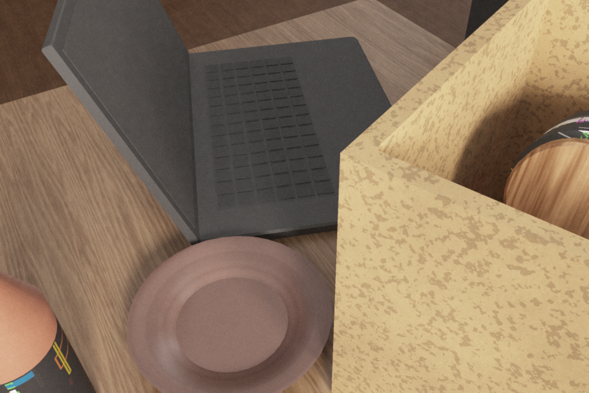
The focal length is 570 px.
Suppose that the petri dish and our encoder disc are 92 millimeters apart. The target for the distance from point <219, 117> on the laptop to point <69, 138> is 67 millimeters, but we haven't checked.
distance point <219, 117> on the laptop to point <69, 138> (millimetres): 170
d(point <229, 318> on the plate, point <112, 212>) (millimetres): 179
